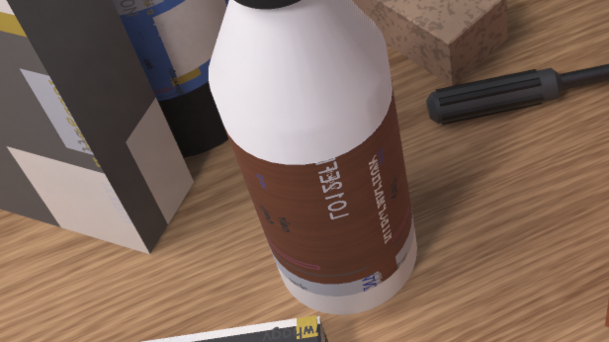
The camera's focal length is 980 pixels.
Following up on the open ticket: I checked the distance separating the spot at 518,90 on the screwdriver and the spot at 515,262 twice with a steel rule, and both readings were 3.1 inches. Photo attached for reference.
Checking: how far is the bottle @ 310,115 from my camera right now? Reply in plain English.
The bottle @ 310,115 is at a depth of 11.3 inches.
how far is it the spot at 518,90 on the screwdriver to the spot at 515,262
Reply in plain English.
Going straight from the spot at 518,90 on the screwdriver to the spot at 515,262 covers 3.1 inches.
